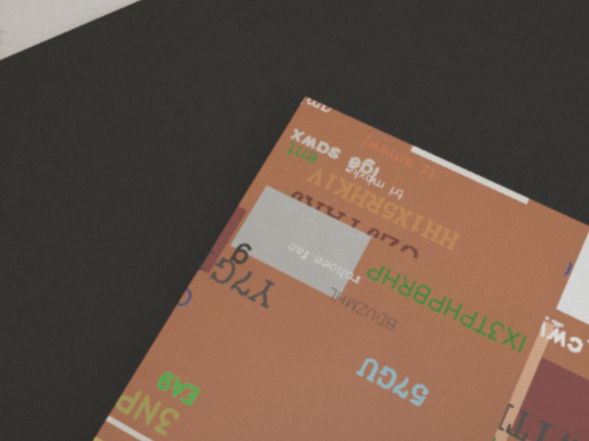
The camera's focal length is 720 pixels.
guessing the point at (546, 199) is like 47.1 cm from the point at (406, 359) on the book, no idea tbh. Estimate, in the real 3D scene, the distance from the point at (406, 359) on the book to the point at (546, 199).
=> 8.2 cm.
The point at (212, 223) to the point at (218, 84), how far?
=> 5.9 cm.
